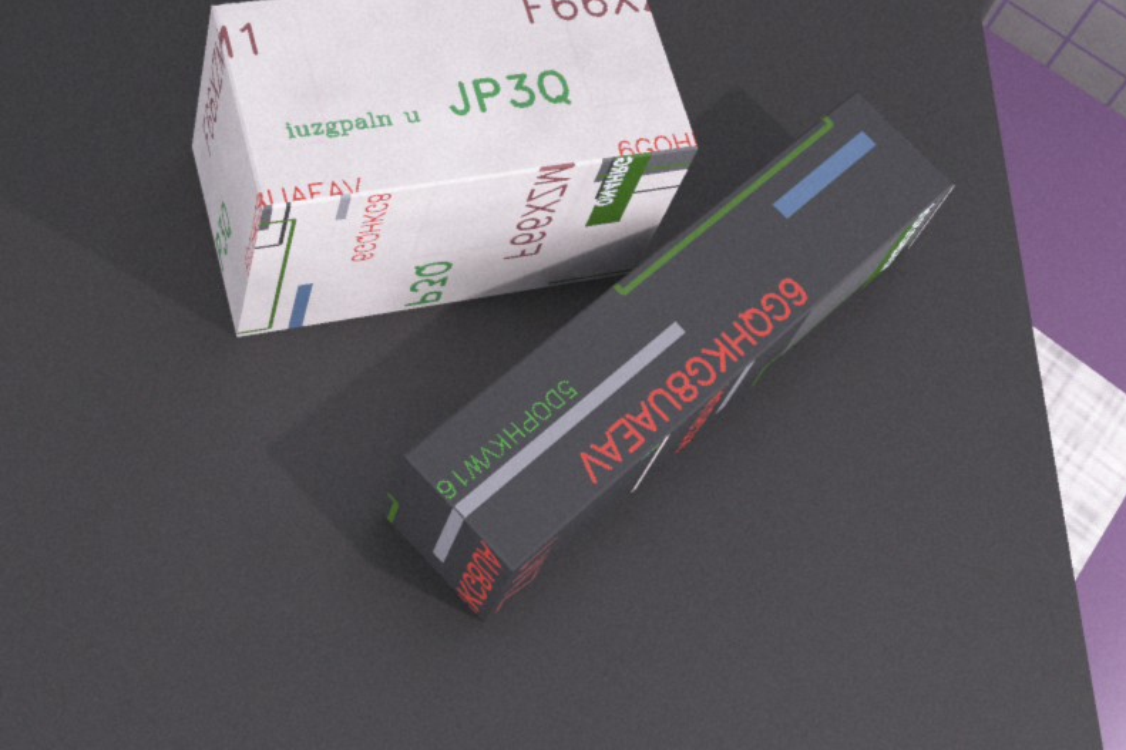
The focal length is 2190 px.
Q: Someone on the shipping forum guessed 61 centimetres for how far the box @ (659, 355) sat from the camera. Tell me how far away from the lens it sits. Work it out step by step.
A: Actual span ≈ 19.3 cm
Edge pixels: (424, 555), (902, 134)
Apparent span = √((902 − 424)² + (555 − 134)²) = 637 px
Depth = focal length × actual span ÷ apparent span = 2190 × 19.3 ÷ 637 = 66.4 cm
